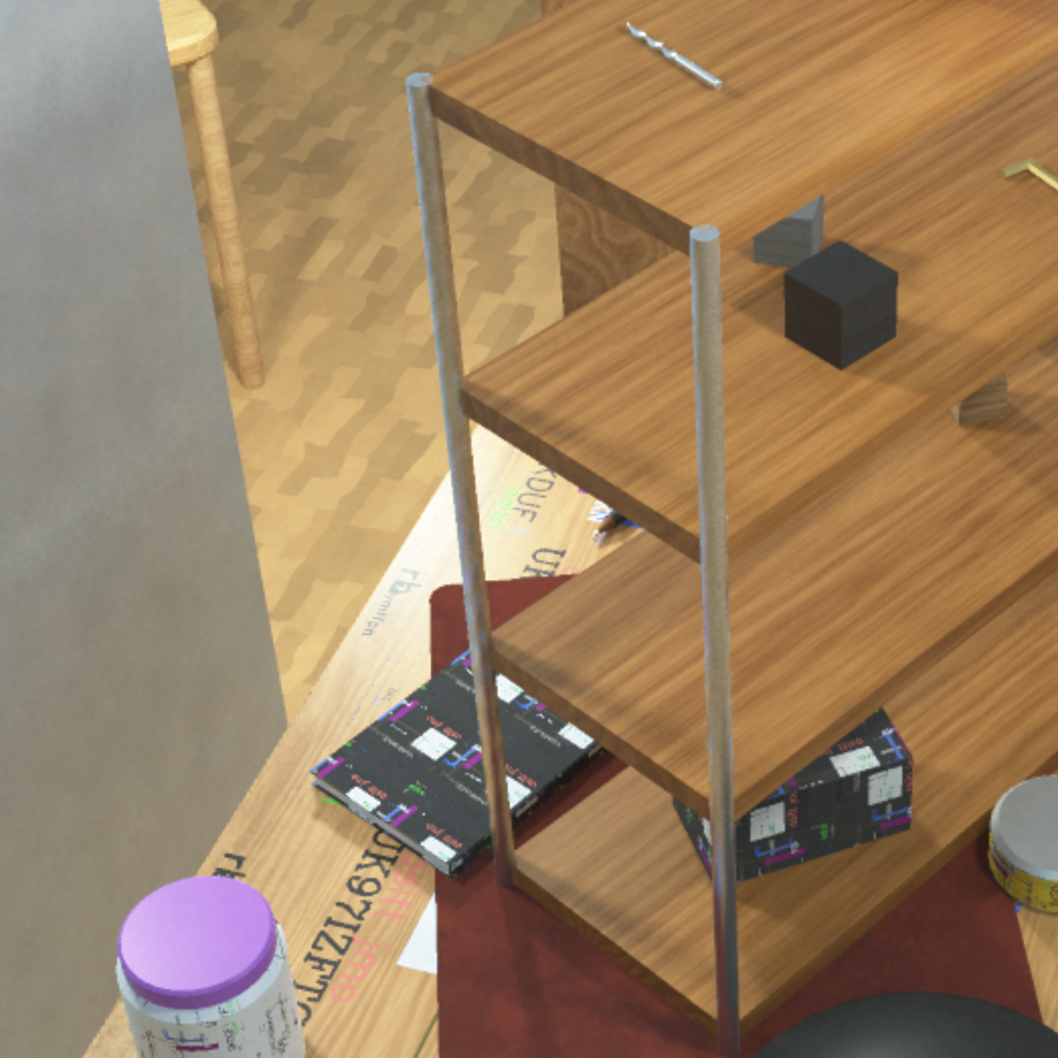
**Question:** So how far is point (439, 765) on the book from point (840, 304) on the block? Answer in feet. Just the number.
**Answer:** 1.6

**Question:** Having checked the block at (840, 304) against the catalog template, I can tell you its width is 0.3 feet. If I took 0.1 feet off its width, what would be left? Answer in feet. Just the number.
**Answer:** 0.2

